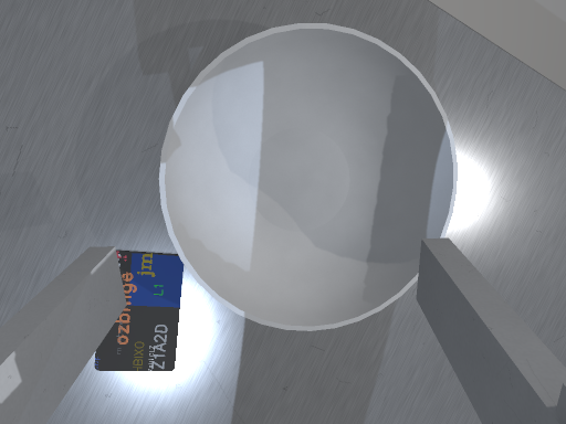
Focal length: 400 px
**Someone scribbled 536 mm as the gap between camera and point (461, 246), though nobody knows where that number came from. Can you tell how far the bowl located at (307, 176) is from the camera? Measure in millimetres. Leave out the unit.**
284

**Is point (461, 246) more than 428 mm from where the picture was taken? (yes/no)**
No.

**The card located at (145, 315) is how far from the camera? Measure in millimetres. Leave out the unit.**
278

